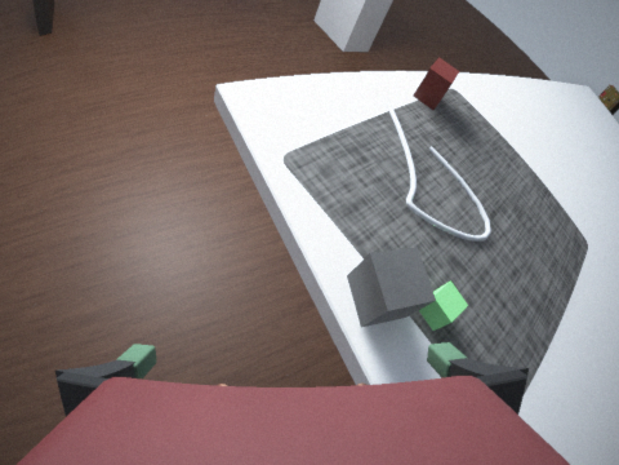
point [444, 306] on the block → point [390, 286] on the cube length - 7cm.
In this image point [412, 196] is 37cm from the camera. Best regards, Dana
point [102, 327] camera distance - 99cm.
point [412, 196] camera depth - 37cm.
